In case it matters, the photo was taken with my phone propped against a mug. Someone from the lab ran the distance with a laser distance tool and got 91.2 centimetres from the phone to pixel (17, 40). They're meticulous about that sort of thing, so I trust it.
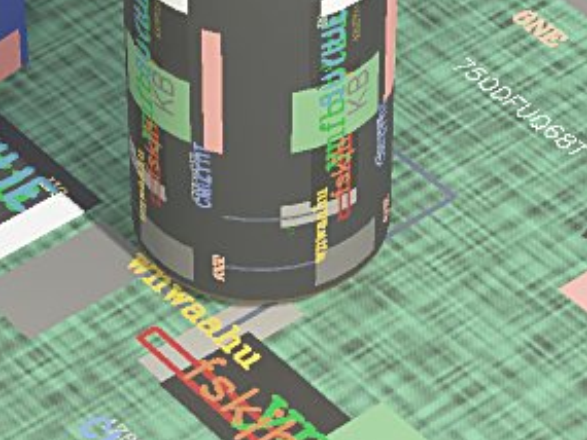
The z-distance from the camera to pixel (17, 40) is 91.2 centimetres.
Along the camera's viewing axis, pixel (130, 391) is 83.1 centimetres out.
